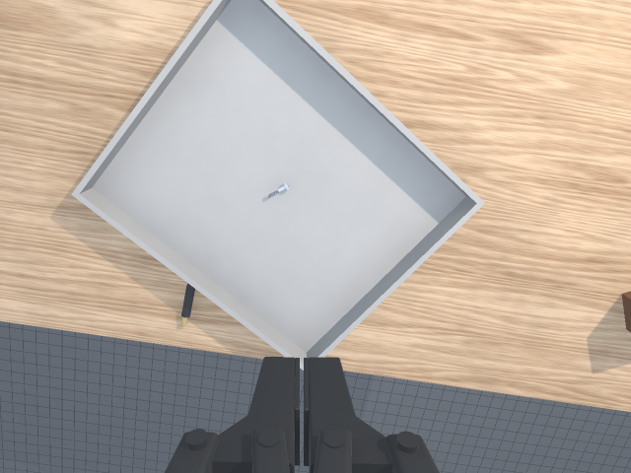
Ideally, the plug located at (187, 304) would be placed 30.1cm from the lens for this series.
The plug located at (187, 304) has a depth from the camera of 42.7cm.
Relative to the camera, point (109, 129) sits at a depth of 38.1cm.
